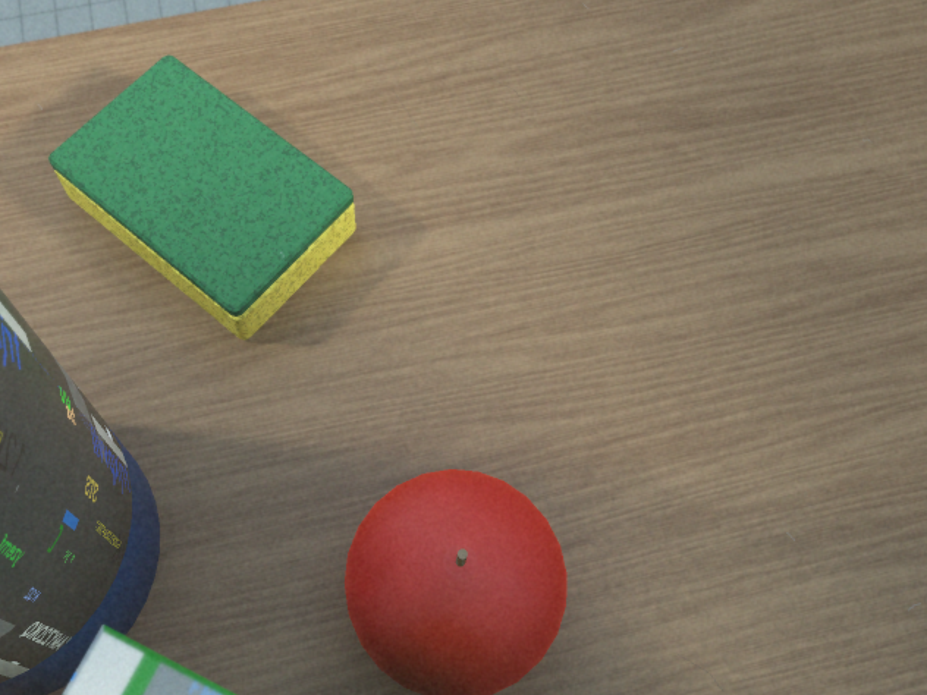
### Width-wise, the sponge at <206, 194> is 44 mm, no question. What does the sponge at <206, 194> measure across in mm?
44

